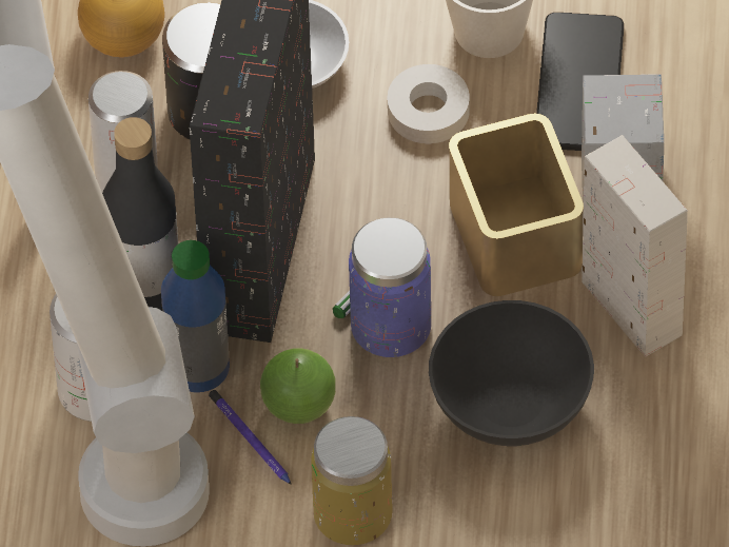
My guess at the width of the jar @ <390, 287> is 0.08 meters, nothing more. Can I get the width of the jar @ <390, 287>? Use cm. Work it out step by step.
Distance ≈ 512.8 cm
Edge pixels: (350, 287), (430, 286)
Size in pixels = √((430 − 350)² + (287 − 286)²) = 80 px
Focal length ≈ 6290 px
Real size = distance × size in pixels ÷ focal length = 512.8 × 80 ÷ 6290 = 6.5 cm
